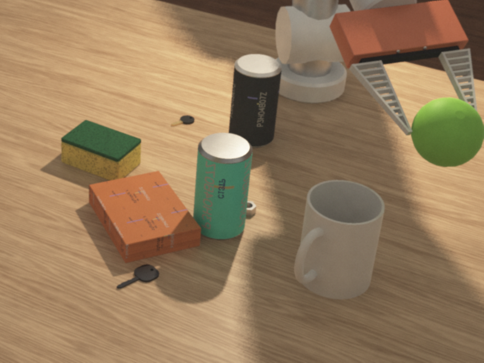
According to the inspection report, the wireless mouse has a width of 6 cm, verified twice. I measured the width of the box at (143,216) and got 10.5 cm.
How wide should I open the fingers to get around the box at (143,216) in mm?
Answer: 105
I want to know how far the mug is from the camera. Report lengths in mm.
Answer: 1071
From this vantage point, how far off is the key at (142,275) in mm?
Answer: 1134
